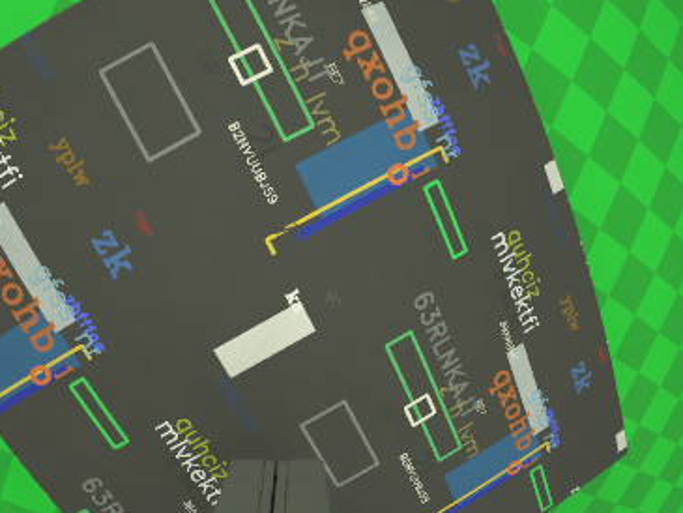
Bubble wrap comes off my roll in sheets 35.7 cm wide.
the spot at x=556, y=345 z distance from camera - 14.3 cm
